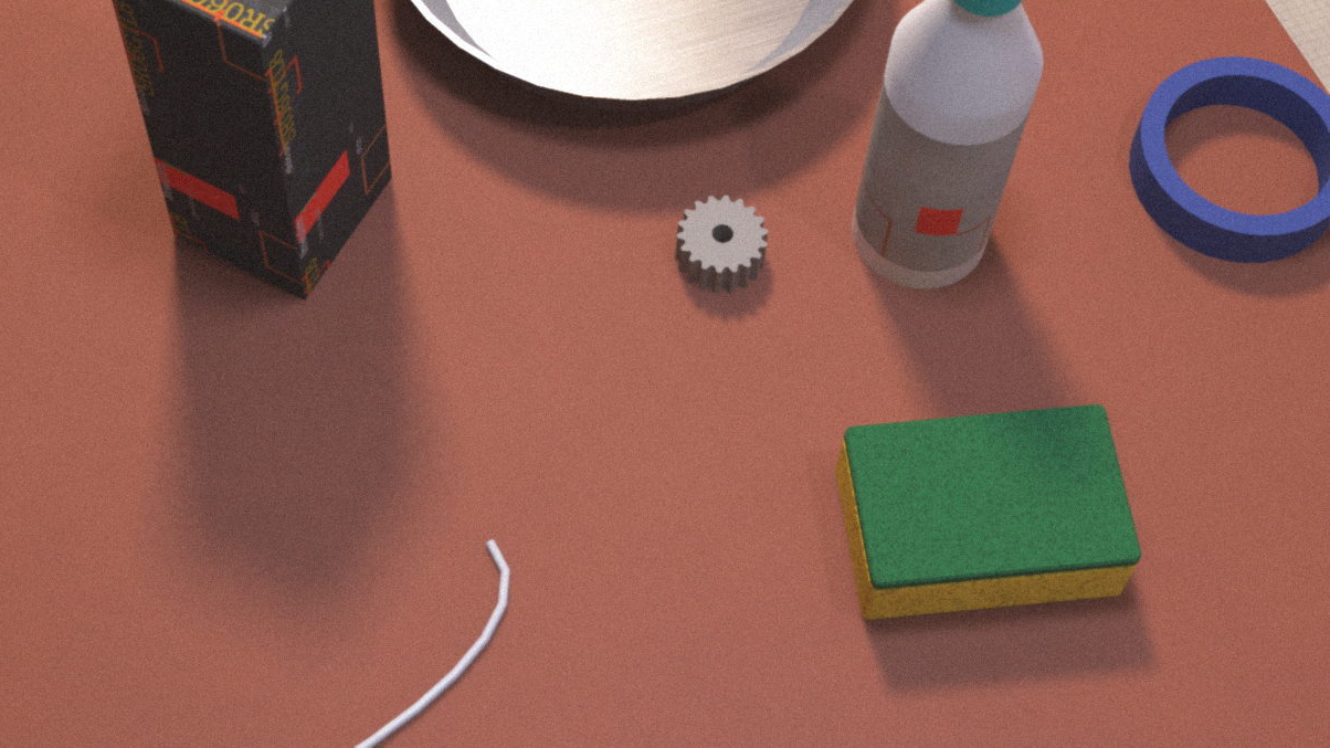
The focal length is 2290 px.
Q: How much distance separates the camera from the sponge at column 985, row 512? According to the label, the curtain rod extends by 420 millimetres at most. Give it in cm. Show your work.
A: Real size ≈ 7.8 cm
Endpoints: (978, 415), (997, 606)
Size in pixels = √((997 - 978)² + (606 - 415)²) = 192 px
Distance from the camera = focal length · real size / size in pixels = 2290 · 7.8 / 192 = 93.0 cm
